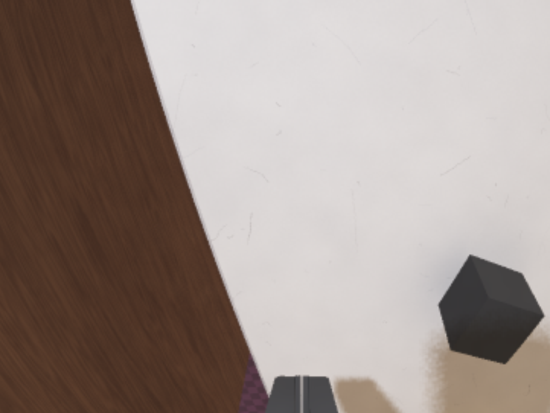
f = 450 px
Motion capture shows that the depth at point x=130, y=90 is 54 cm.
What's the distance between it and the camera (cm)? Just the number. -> 54
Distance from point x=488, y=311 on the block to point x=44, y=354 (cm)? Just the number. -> 32.2
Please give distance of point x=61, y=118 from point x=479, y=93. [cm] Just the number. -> 37.7
